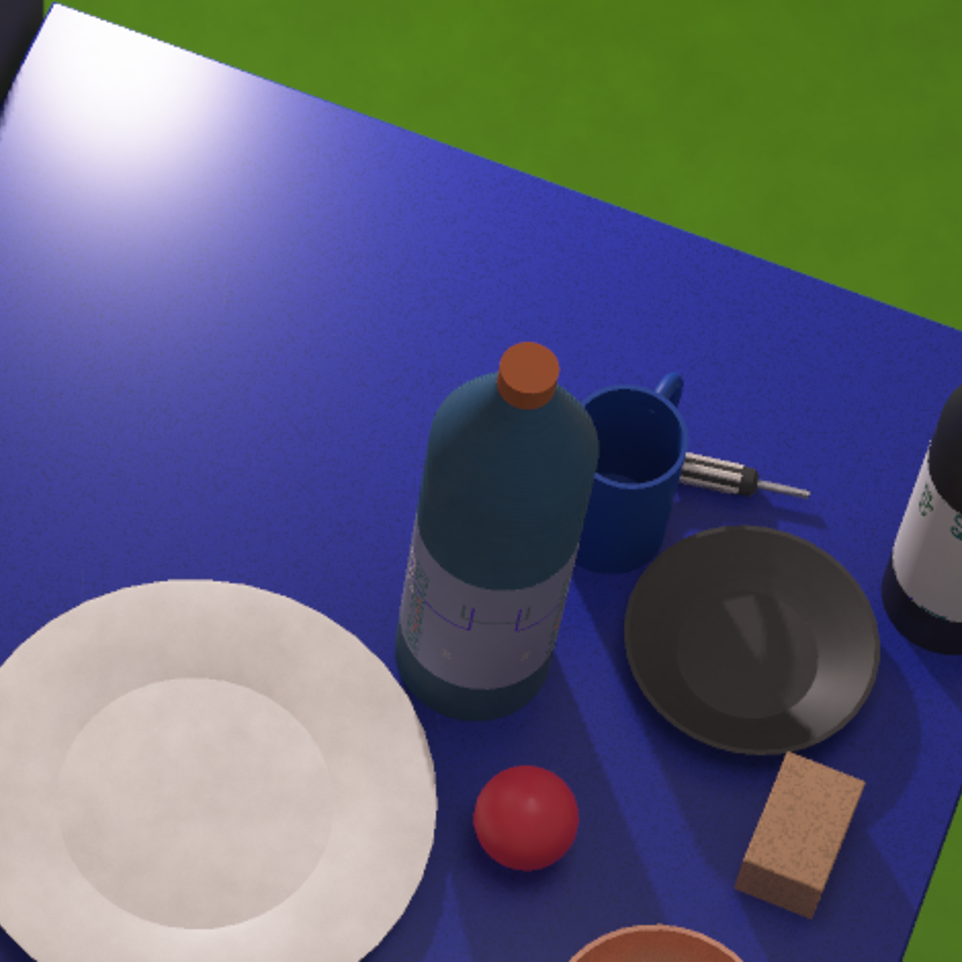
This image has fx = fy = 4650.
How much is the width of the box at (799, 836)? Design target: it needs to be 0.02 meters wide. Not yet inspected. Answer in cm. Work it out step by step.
Depth ≈ 251.4 cm
Edges: (759, 819), (837, 850)
Apparent size = √((837 − 759)² + (850 − 819)²) = 84 px
Real size = depth × apparent size ÷ focal length = 251.4 × 84 ÷ 4650 = 4.5 cm
